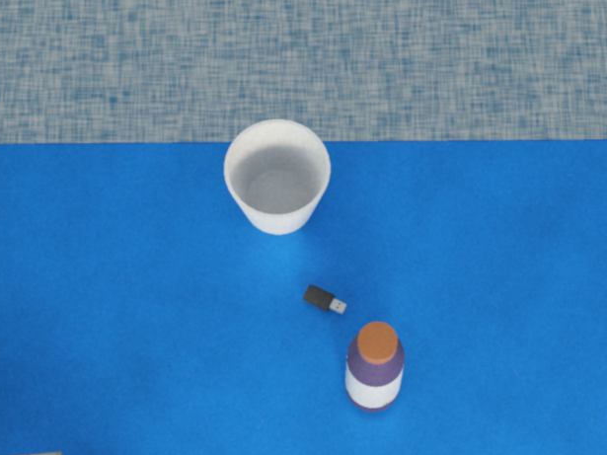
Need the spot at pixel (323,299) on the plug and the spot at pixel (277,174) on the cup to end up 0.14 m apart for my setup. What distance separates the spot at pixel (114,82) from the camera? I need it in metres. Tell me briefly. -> 2.46 m or so.
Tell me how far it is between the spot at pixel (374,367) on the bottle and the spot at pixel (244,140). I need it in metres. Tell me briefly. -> About 0.23 m.
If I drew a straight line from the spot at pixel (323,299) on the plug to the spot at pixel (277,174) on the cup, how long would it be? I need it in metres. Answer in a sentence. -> They're about 0.12 m apart.
